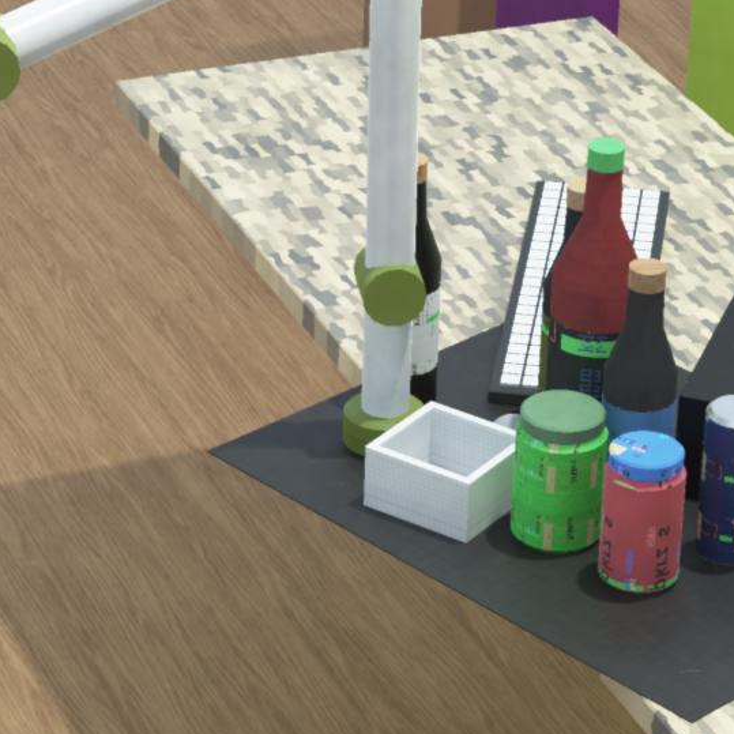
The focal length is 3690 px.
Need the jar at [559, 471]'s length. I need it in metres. 0.13 m
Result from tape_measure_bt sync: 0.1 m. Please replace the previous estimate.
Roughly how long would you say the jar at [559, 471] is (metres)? 0.1 m
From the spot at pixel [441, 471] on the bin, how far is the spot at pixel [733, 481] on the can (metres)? 0.18 m
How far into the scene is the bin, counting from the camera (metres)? 2.27 m
